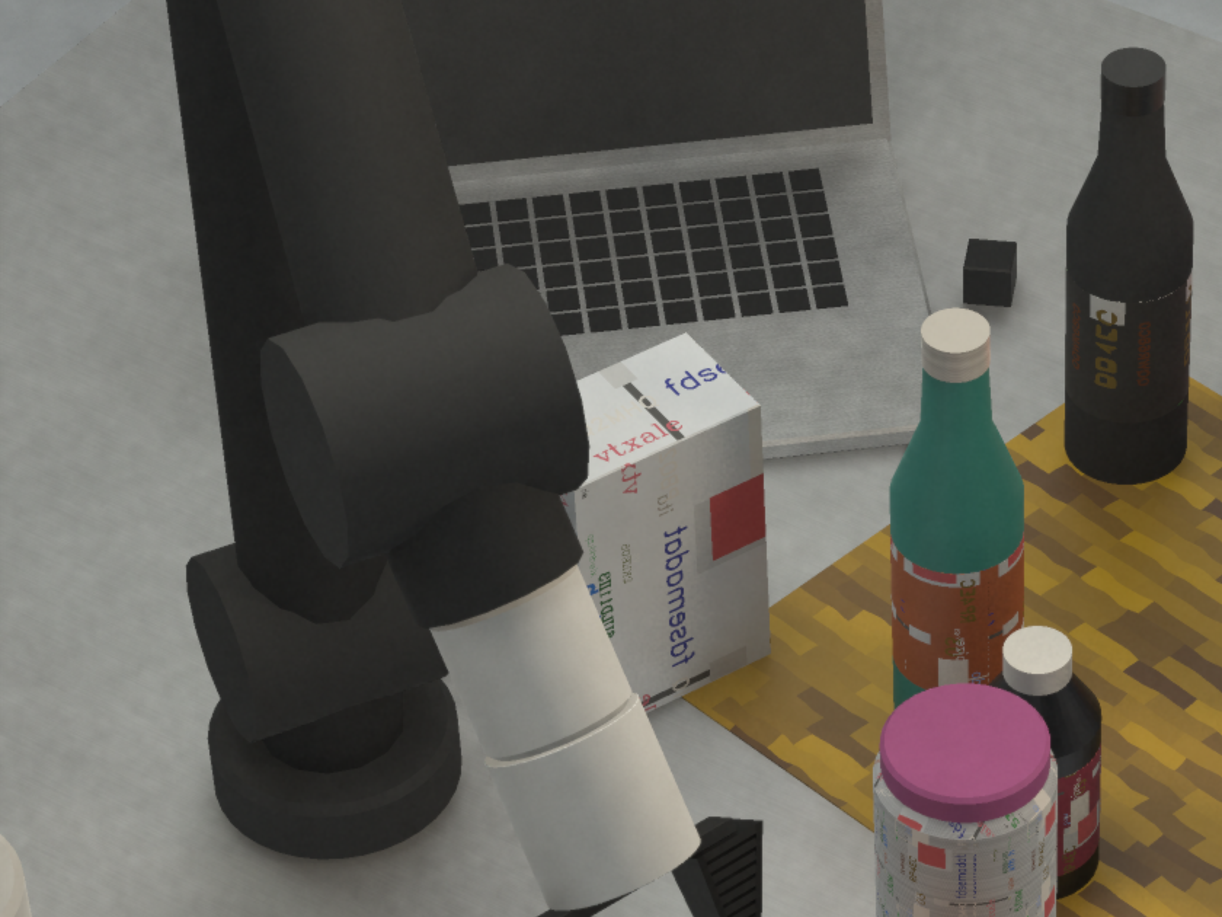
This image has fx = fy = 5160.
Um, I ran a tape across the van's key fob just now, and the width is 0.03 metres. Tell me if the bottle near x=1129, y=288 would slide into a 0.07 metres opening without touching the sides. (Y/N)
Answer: Y
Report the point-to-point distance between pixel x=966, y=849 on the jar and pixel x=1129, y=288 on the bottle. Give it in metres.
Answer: approximately 0.36 metres
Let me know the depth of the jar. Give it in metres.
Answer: approximately 2.16 metres
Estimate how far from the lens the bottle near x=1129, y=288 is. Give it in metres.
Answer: approximately 2.42 metres
